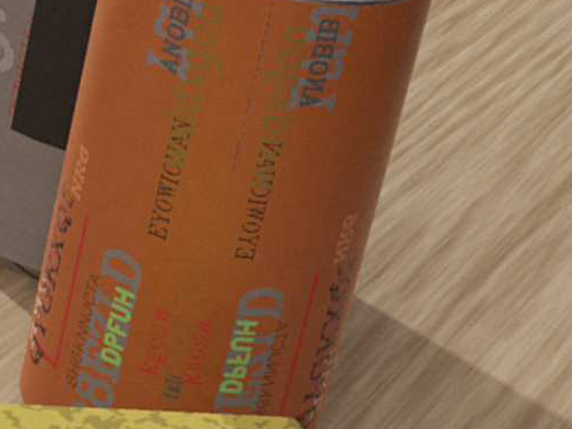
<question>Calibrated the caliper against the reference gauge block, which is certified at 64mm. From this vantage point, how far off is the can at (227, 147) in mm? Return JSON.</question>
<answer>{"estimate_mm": 537}</answer>
